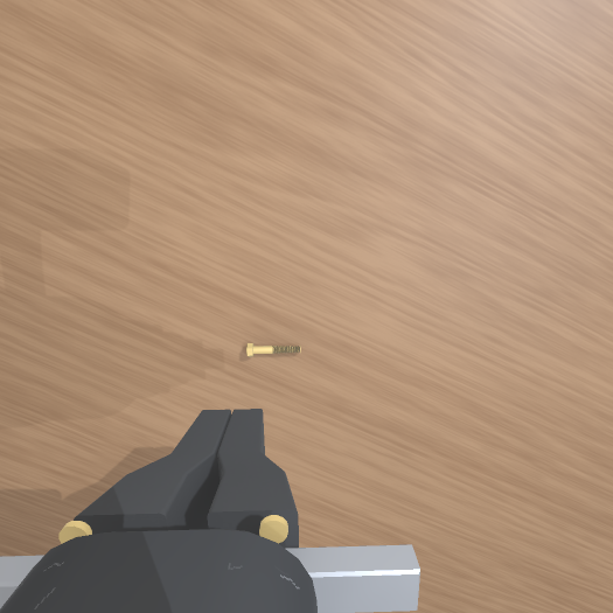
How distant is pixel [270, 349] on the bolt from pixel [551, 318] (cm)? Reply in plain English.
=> Roughly 13.9 centimetres.
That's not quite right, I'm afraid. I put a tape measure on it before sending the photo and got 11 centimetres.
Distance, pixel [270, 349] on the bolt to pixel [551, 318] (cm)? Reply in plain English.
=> I get 11 centimetres.
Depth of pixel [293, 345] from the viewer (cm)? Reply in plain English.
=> The depth is 13.7 centimetres.
